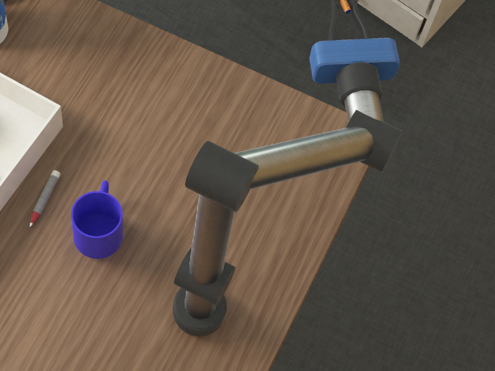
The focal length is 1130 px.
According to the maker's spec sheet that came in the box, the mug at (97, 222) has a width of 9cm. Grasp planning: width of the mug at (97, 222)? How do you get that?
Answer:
Physical size ≈ 9.0 cm (from the question)
So the width is 9.0 cm.
